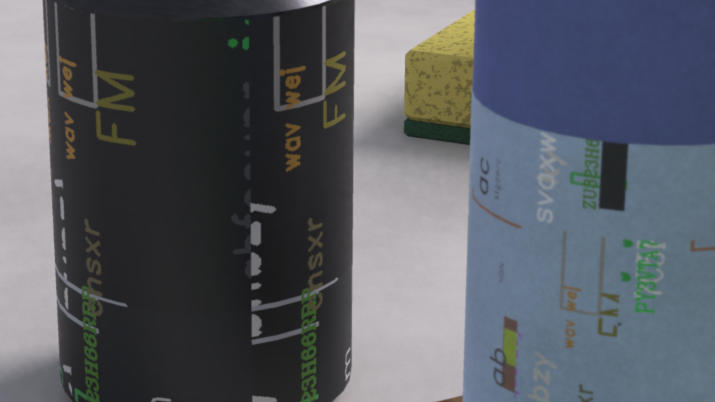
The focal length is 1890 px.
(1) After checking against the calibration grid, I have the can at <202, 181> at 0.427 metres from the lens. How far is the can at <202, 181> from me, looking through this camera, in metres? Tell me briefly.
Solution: It's 0.427 metres.
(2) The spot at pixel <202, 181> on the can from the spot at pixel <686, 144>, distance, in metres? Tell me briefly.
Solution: I get 0.152 metres.
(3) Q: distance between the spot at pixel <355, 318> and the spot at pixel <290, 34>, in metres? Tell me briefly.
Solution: I get 0.125 metres.
